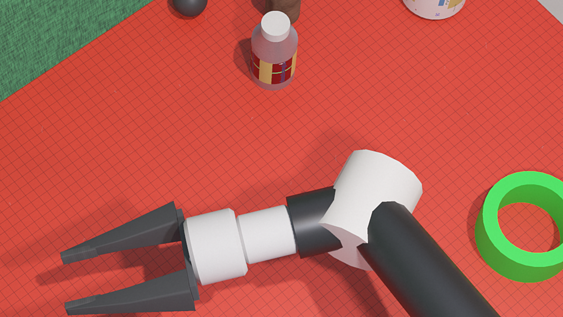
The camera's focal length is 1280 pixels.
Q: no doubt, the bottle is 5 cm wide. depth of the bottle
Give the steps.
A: True span ≈ 5.0 cm (your figure)
Endpoints: (250, 49), (296, 51)
Span in pixels = √((296 − 250)² + (51 − 49)²) = 46 px
Distance = focal length × true span ÷ span in pixels = 1280 × 5.0 ÷ 46 = 139.1 cm
